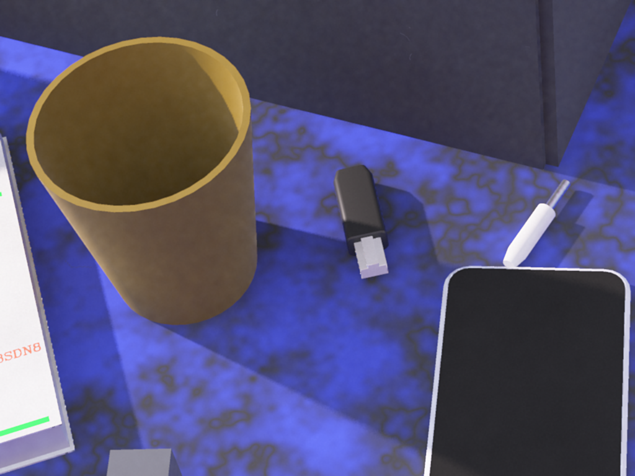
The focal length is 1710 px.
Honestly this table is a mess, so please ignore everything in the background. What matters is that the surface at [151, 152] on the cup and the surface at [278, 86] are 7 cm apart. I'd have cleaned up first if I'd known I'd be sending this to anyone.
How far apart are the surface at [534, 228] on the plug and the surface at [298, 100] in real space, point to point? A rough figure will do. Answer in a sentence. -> I get 12 cm.
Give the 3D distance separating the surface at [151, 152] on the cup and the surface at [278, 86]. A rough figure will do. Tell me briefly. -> Using the given value, 7 cm.
